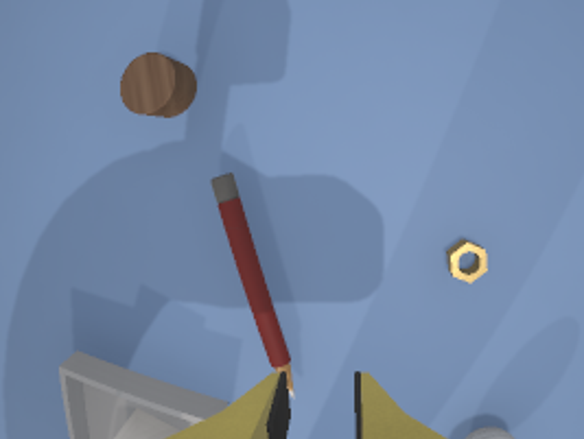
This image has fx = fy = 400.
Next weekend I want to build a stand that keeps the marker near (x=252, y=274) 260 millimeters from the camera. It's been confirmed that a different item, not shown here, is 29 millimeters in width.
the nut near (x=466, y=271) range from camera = 194 millimeters
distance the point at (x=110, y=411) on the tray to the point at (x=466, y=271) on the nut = 263 millimeters
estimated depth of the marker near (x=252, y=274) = 206 millimeters
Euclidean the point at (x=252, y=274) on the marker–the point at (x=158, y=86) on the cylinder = 107 millimeters
